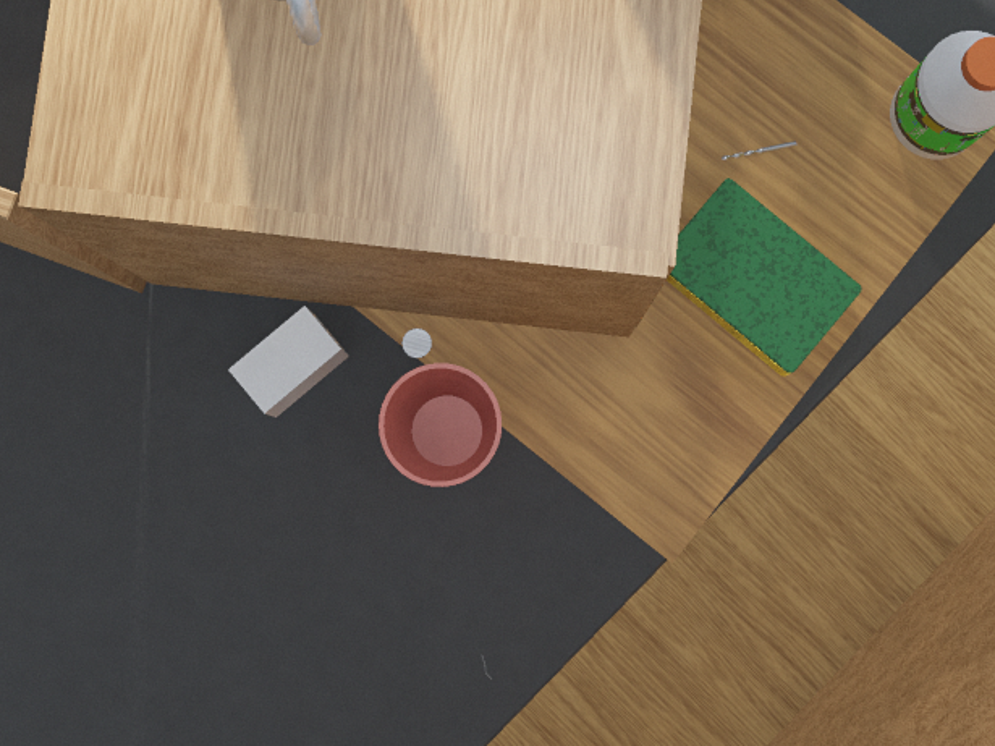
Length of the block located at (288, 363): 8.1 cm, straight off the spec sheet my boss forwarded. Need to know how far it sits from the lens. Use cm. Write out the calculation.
True size: about 8.1 cm (your figure)
Edges: (249, 395), (327, 330)
Size in pixels = sqrt((327 - 249)^2 + (395 - 330)^2) = 102 px
Focal length: about 1750 px
Depth = focal length * true size / size in pixels = 1750 * 8.1 / 102 = 139.0 cm
